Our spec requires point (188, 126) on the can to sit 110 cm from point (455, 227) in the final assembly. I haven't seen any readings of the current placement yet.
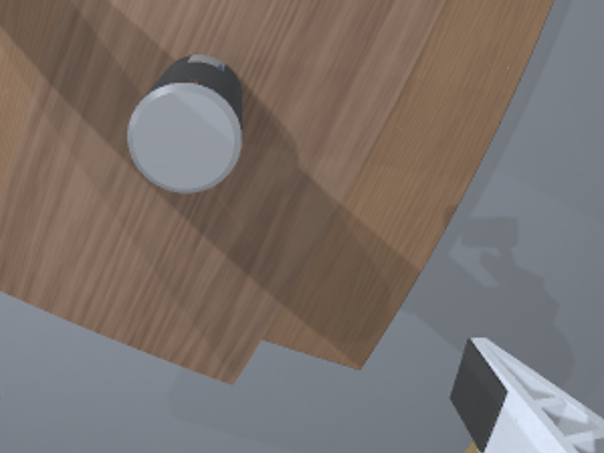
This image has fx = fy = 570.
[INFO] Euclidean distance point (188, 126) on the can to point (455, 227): 108.9 cm
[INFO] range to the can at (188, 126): 30.8 cm
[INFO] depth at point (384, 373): 147.6 cm
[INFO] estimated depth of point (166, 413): 148.4 cm
